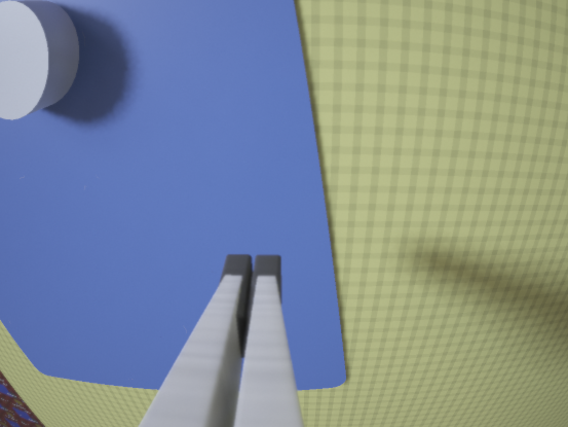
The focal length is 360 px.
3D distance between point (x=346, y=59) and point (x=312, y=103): 22 mm
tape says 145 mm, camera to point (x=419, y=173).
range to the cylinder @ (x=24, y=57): 106 mm
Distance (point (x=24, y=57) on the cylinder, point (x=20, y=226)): 107 mm
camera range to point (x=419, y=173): 145 mm
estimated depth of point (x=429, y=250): 163 mm
